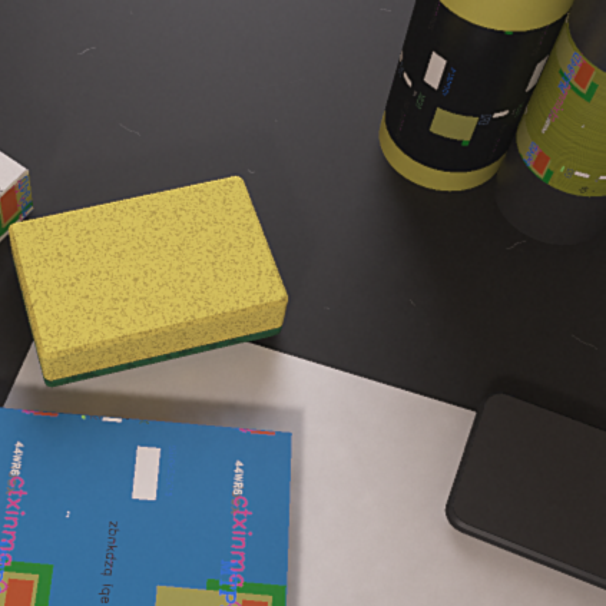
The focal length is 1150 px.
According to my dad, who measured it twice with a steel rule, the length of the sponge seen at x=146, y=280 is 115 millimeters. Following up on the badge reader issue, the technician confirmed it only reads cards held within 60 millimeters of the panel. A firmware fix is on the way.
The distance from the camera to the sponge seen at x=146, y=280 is 526 millimeters.
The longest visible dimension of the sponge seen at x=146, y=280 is 115 millimeters.
